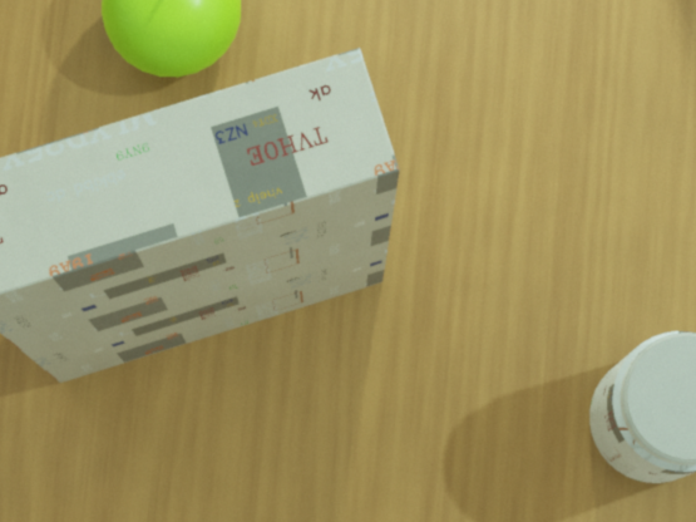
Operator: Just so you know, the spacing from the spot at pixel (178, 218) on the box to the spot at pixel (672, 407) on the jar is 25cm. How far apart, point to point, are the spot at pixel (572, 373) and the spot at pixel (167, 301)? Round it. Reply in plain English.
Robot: It comes to 22cm.
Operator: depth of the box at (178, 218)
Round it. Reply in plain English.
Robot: That's 75cm.
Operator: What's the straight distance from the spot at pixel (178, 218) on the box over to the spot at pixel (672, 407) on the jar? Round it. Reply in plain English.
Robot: 25cm, going by the figure you gave.
